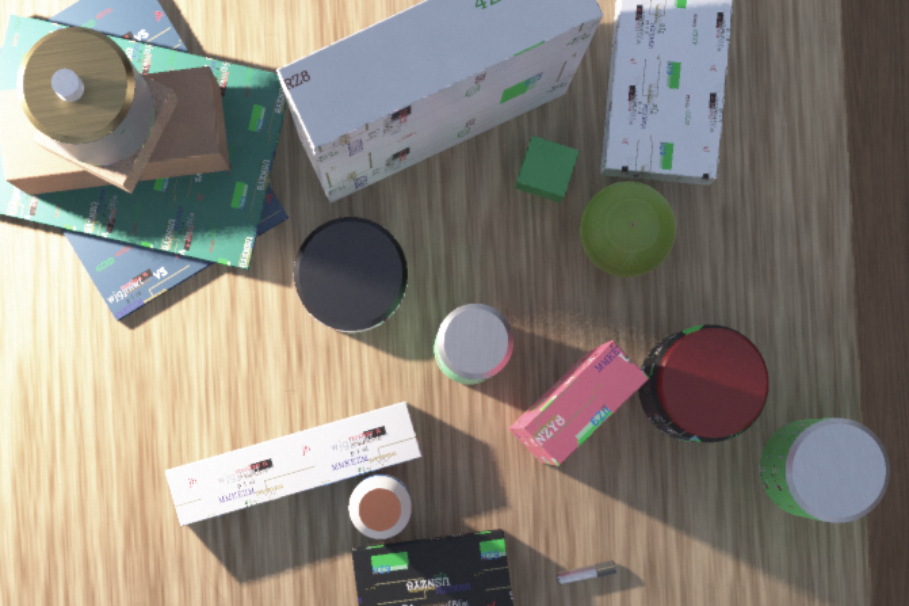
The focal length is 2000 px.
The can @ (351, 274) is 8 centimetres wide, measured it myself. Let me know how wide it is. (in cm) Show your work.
Actual span = 8.0 cm (your figure)
Answer: 8.0 cm
